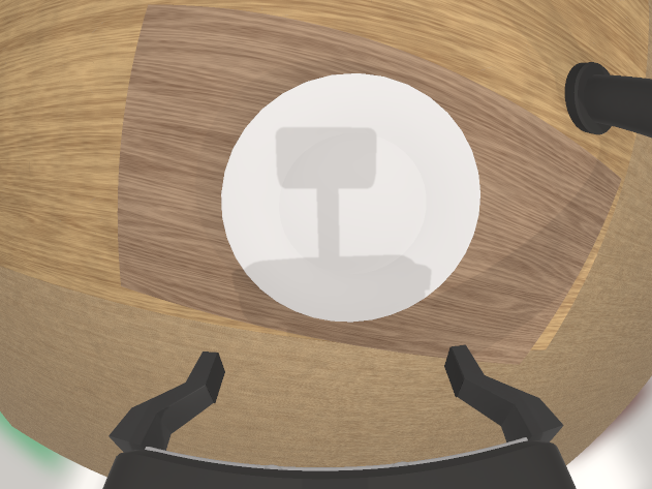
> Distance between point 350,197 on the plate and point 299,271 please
9.7cm.
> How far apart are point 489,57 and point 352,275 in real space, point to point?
28.1cm.
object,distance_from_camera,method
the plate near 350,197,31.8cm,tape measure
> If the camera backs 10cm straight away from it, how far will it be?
41.8cm.
